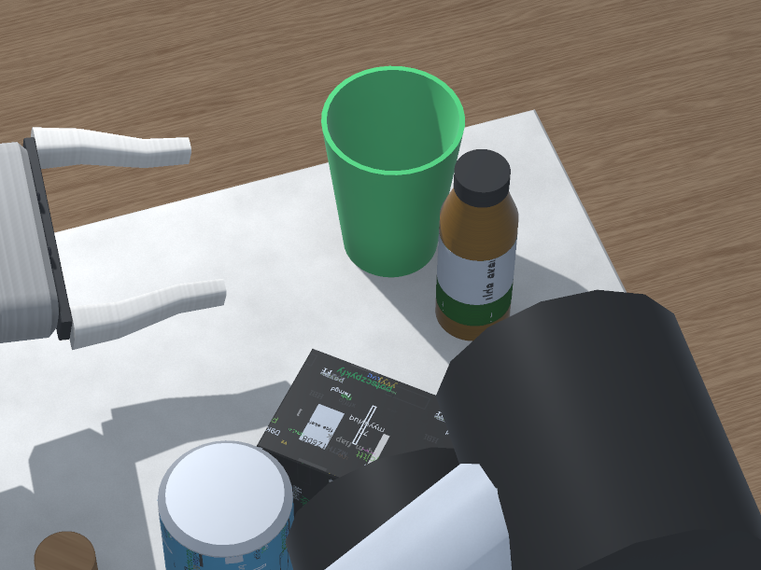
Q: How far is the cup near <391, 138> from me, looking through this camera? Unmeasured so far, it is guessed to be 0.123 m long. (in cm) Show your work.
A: Actual size ≈ 12.2 cm
Endpoints: (359, 266), (405, 67)
Size in pixels = √((405 - 359)² + (266 - 67)²) = 204 px
Focal length ≈ 2360 px
Distance = focal length × actual size / size in pixels = 2360 × 12.2 / 204 = 141.1 cm
